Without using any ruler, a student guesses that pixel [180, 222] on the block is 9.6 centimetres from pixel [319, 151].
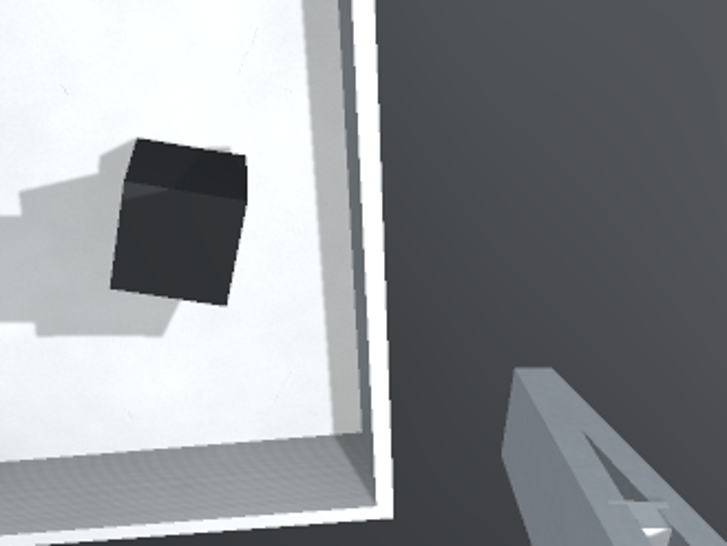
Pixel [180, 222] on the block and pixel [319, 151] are 4.7 centimetres apart.
